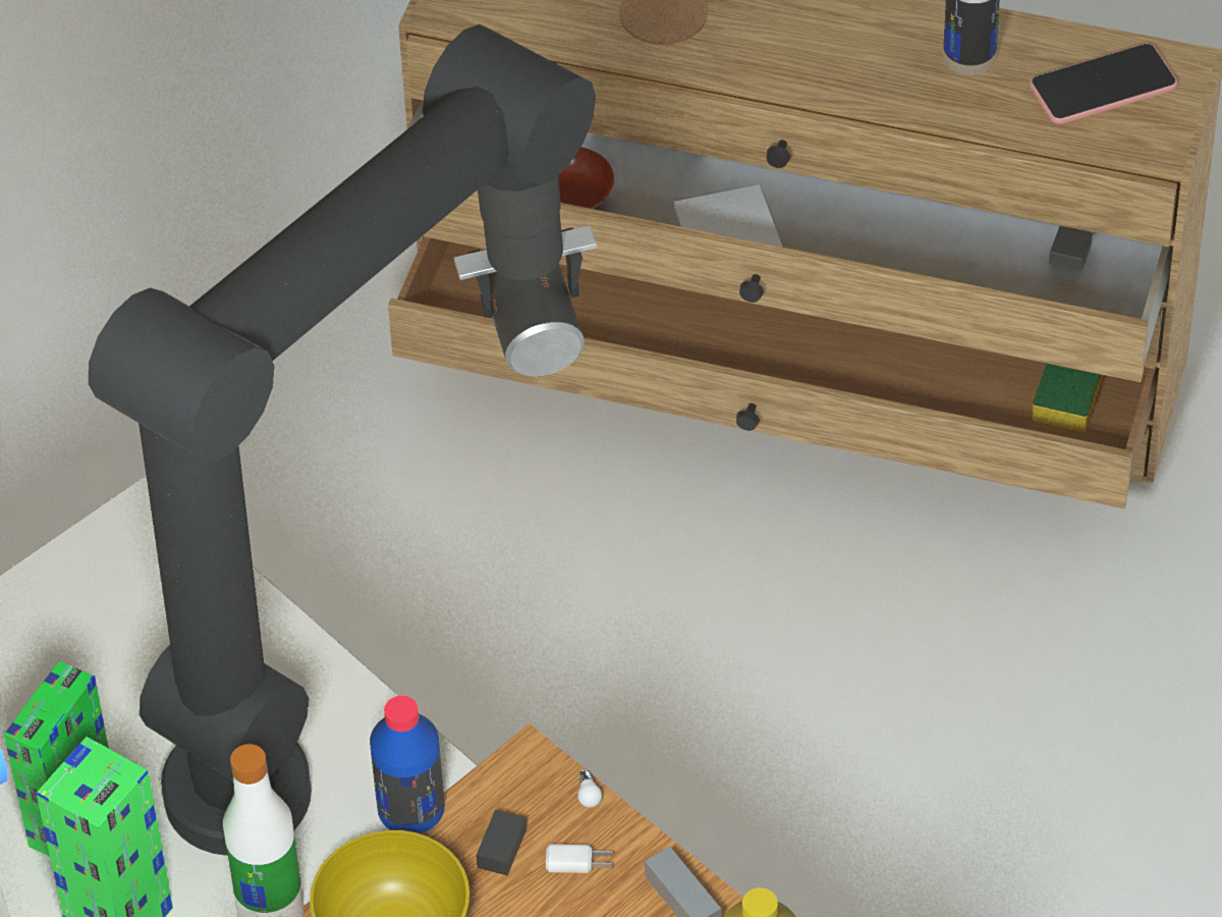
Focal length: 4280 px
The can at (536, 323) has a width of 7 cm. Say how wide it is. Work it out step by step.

Physical size = 7.0 cm (given)
There's nothing to calculate: the width is 7.0 cm.
